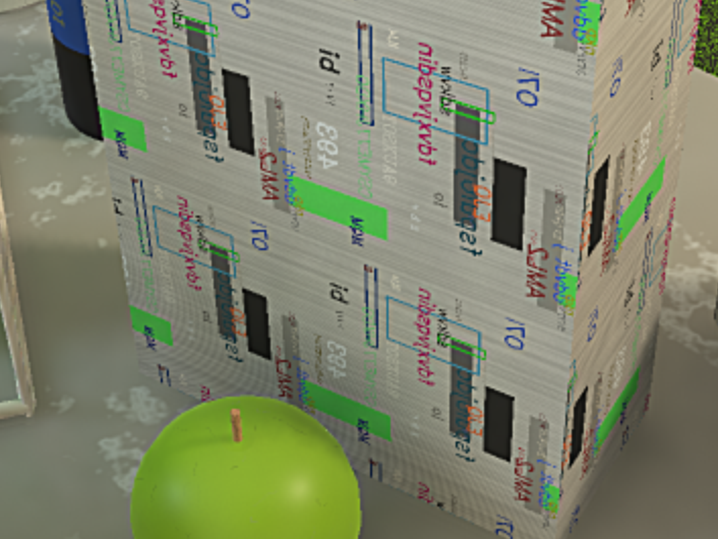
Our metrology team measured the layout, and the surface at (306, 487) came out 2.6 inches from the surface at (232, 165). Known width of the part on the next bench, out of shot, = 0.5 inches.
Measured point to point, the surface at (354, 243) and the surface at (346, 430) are 2.3 inches apart.
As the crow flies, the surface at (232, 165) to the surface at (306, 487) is 2.6 inches.
